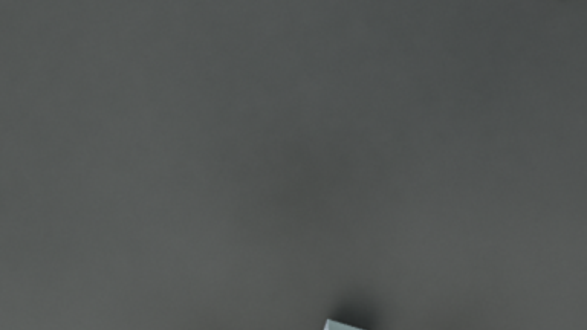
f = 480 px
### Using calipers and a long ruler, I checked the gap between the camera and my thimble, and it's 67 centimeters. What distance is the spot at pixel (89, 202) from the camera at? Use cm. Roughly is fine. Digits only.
22

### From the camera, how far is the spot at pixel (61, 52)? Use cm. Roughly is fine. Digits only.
22

